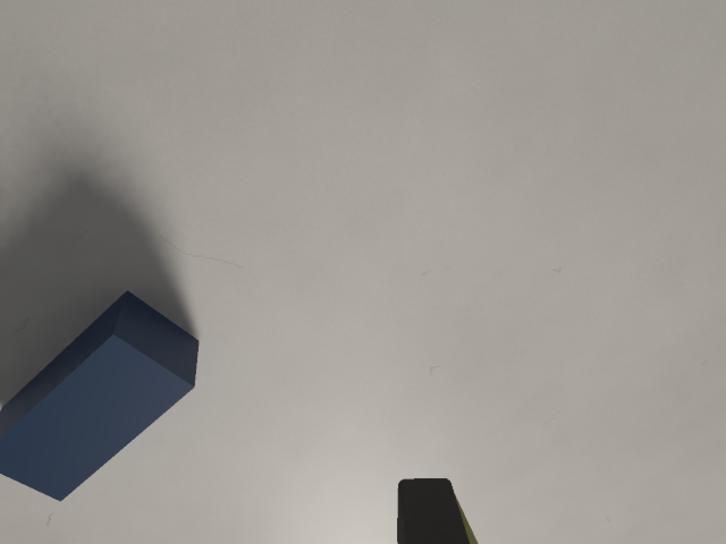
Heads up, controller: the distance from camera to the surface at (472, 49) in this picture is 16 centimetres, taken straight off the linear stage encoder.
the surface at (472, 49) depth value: 16 centimetres
